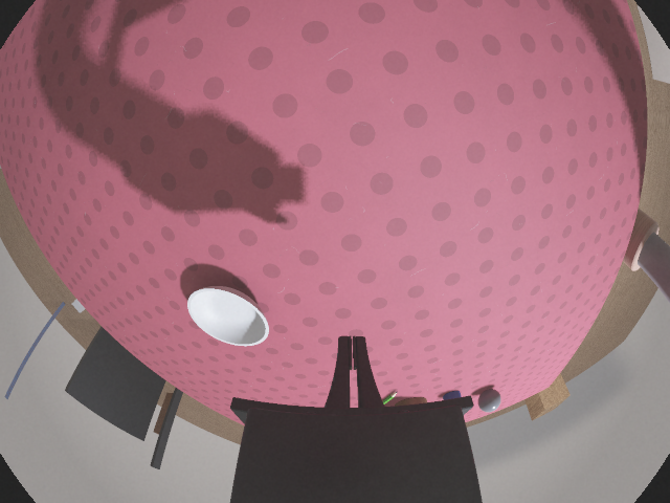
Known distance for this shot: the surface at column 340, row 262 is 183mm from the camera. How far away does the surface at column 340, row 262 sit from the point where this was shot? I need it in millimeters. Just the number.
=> 183
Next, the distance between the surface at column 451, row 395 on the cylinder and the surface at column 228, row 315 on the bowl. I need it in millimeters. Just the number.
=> 374
